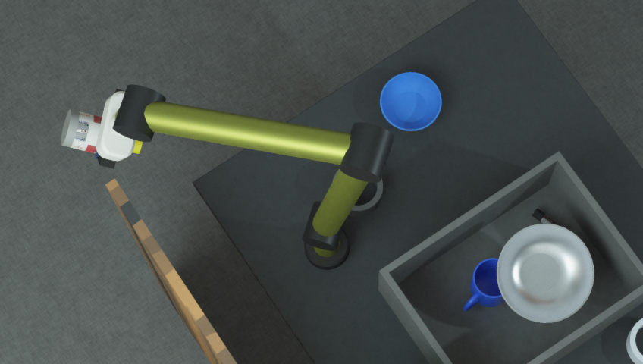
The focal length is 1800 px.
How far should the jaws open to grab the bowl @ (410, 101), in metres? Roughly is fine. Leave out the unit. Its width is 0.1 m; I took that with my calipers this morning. 0.1
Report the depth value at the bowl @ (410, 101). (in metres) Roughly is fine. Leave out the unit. 3
